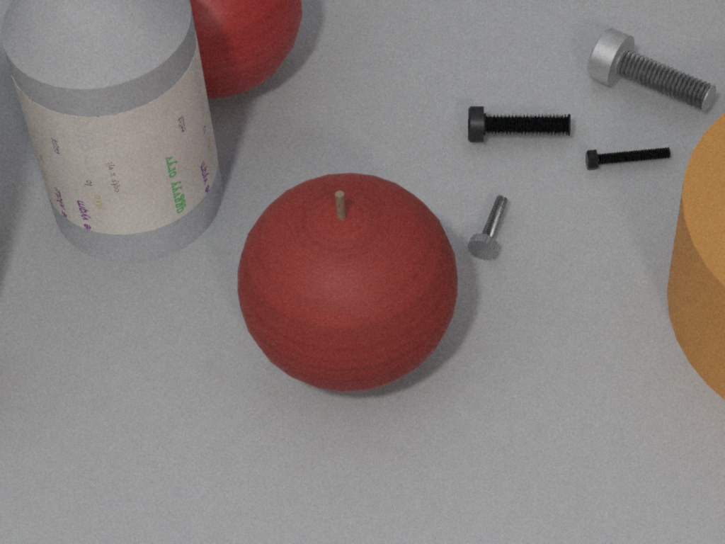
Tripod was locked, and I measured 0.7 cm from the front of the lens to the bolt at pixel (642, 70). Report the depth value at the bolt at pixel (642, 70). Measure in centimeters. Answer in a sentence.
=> About 57.6 cm, going by the photo. Is 0.7 cm a typo?
